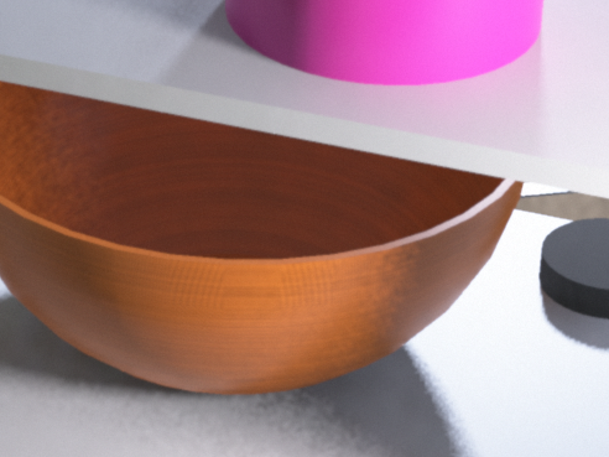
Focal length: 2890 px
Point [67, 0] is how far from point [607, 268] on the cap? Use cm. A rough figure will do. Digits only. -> 24
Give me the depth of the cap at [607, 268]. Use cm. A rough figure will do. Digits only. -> 101
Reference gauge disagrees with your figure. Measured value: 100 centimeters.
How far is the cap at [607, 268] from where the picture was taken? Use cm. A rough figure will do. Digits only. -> 100
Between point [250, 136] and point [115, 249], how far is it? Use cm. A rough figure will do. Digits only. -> 18
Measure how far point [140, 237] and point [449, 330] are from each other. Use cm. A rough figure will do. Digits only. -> 12
